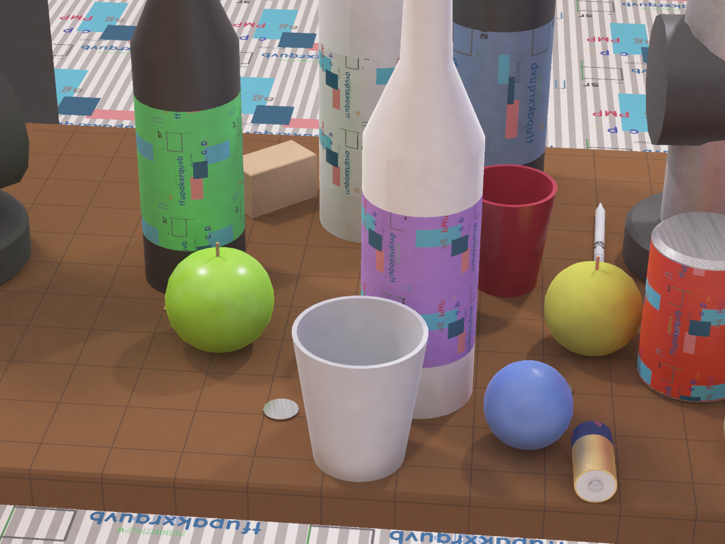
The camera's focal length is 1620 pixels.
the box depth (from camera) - 1.3 m.
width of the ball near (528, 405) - 0.055 m.
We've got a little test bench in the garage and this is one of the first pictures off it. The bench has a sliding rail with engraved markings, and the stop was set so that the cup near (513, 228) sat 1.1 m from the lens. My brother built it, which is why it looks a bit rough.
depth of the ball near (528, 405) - 0.948 m.
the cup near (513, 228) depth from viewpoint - 1.1 m.
